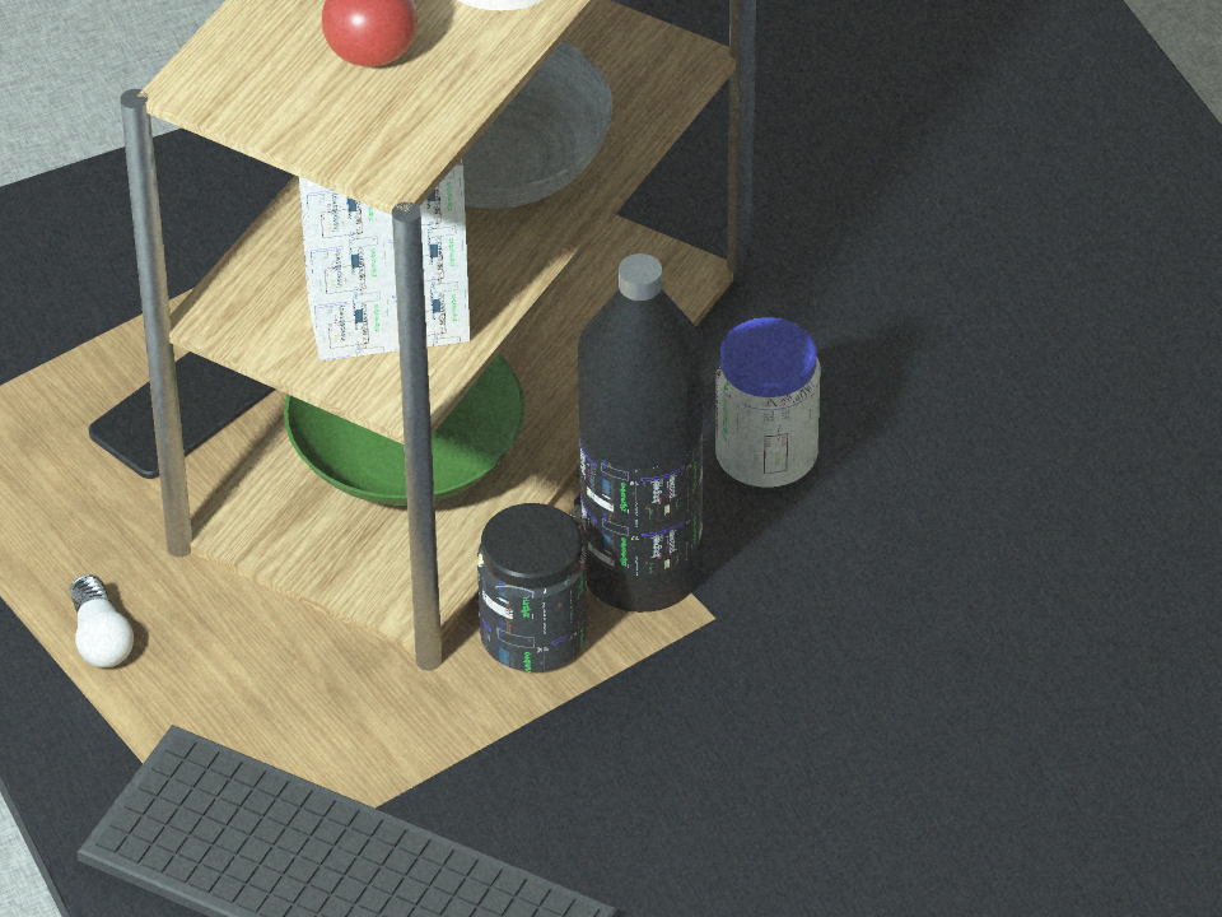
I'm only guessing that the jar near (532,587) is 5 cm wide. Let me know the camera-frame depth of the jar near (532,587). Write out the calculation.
Physical size ≈ 7.6 cm
Edges: (479, 587), (586, 587)
Size in the image = 586 - 479 = 107 px
Focal length ≈ 5260 px
Distance from the camera = focal length * physical size / size in the image = 5260 * 7.6 / 107 = 373.6 cm
